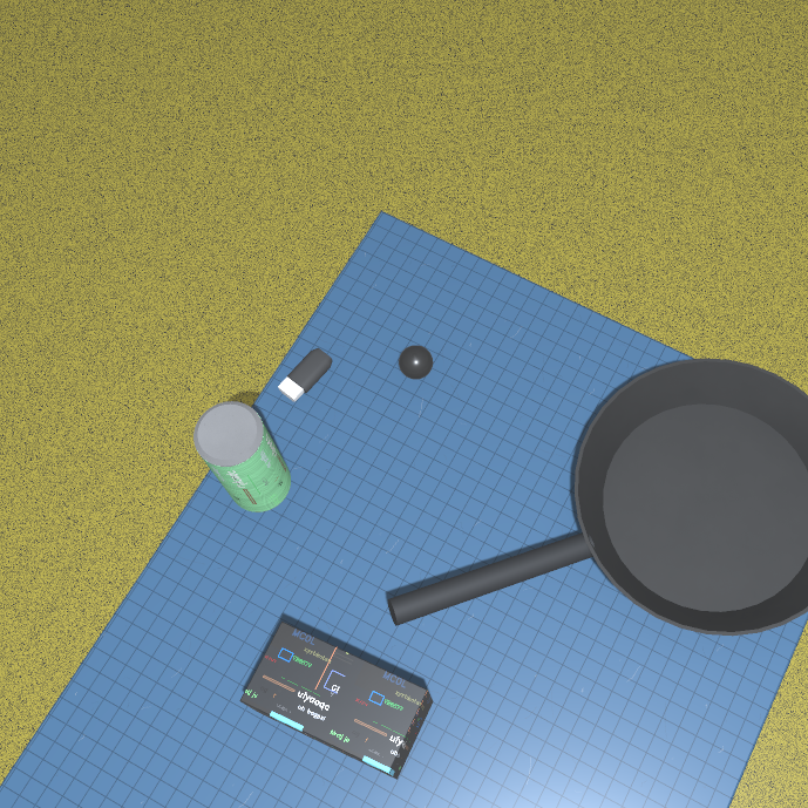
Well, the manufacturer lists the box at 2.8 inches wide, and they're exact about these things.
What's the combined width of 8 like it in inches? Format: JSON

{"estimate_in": 22.4}

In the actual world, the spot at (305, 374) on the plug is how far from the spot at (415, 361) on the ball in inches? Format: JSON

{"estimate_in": 4.3}

